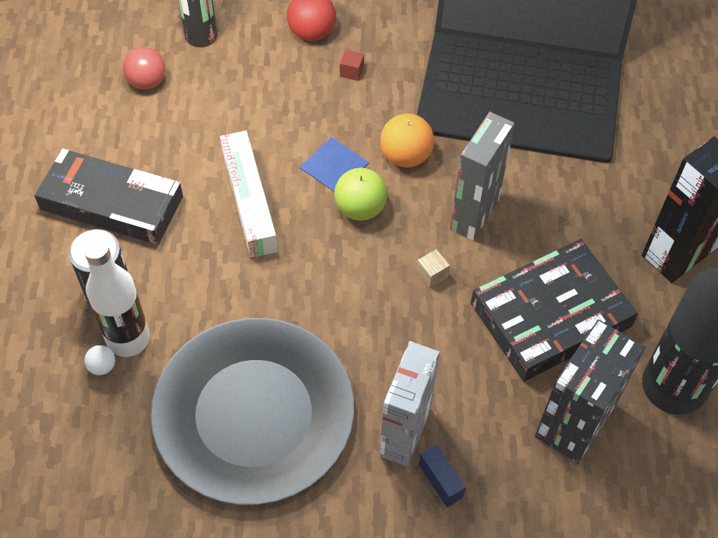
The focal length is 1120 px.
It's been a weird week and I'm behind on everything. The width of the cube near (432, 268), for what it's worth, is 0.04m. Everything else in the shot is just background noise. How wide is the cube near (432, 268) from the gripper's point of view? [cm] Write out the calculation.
True size = 4.0 cm, as given
Answer: 4.0 cm
